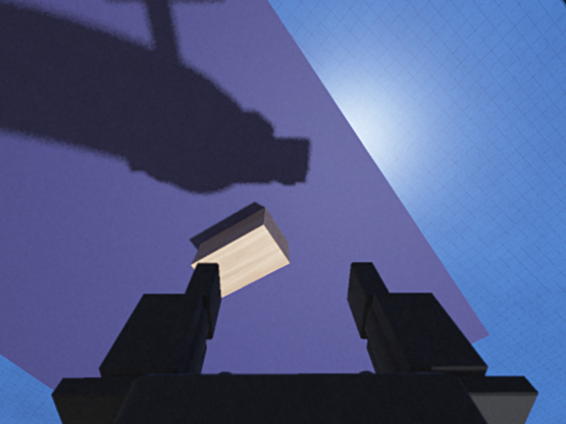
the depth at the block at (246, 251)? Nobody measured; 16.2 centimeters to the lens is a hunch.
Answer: 23.2 centimeters
